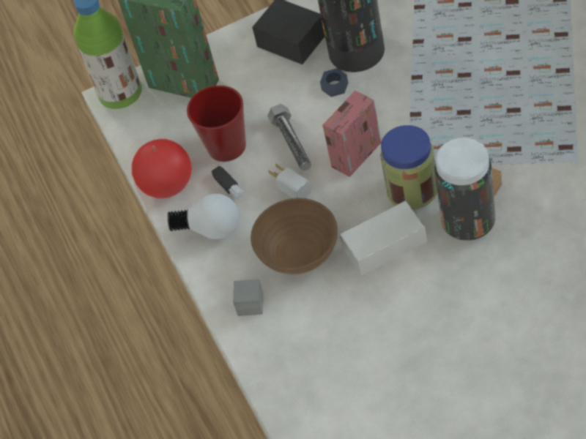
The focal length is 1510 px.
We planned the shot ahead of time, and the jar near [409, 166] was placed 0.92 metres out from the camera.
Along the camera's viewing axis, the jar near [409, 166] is 0.92 metres out.
